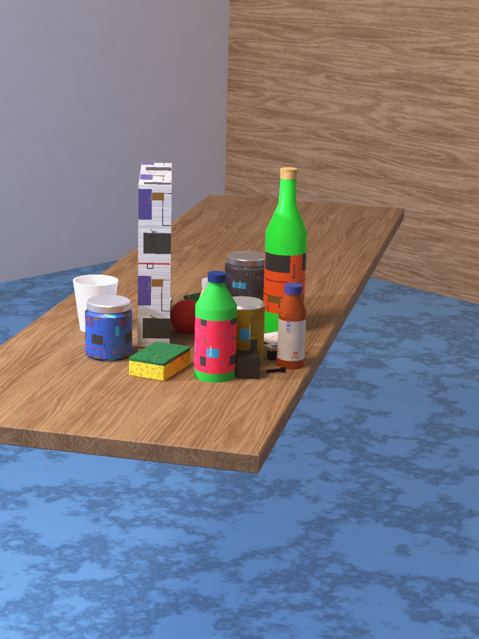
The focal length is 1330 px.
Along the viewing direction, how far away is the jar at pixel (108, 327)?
approximately 2.24 metres
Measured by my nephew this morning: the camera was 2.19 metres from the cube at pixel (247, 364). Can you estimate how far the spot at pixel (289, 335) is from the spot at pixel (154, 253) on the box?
approximately 0.27 metres
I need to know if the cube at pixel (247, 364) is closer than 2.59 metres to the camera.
yes
